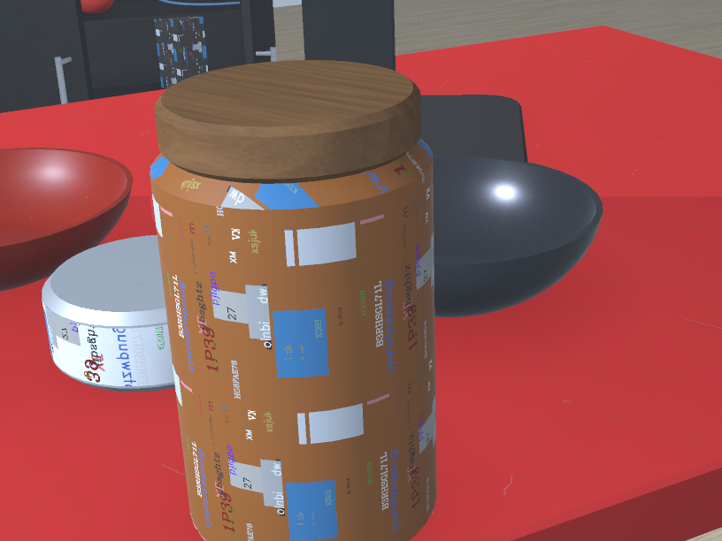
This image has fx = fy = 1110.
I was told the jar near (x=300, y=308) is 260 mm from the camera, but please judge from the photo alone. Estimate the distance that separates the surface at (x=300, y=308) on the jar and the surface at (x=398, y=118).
56 mm
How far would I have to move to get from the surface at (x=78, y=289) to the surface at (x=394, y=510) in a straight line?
179 mm
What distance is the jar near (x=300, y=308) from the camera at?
290 mm
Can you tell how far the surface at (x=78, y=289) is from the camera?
442 mm
